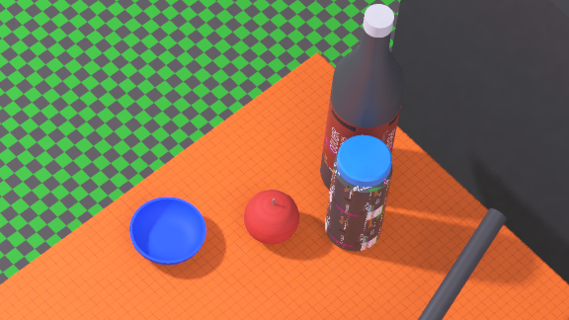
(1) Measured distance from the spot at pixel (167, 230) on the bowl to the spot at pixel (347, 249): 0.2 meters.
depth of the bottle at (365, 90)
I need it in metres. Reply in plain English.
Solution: It's 2.49 meters away.
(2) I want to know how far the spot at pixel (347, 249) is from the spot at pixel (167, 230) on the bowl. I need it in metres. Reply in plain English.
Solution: I get 0.2 meters.
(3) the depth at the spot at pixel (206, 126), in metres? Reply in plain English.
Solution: It's 3.64 meters away.
